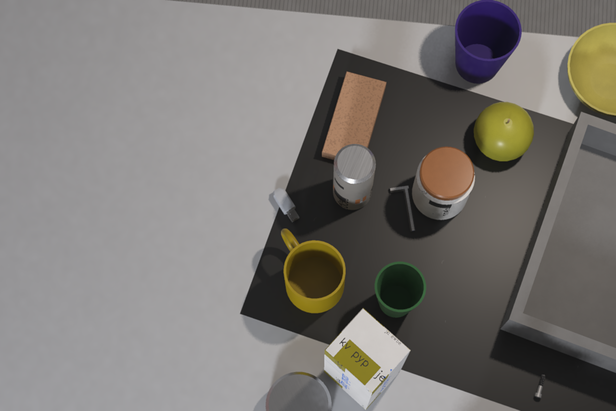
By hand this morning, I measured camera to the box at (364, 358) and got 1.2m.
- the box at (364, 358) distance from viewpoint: 1.2m
